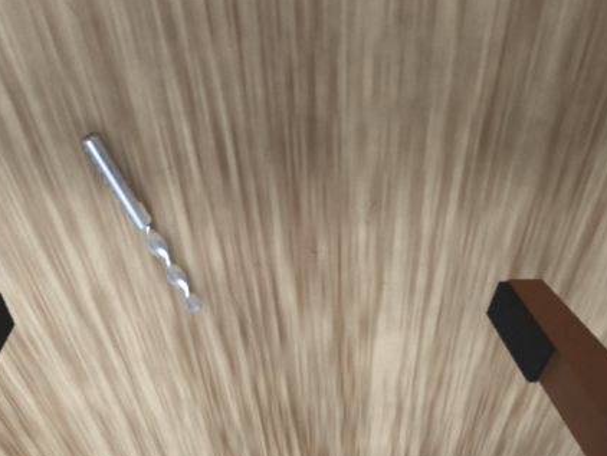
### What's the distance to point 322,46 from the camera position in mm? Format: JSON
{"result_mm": 102}

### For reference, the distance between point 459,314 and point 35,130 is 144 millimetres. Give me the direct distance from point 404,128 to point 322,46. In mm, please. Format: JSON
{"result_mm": 31}

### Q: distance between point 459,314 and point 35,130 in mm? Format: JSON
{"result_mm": 144}

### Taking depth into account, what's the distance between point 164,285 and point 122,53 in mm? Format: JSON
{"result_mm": 75}

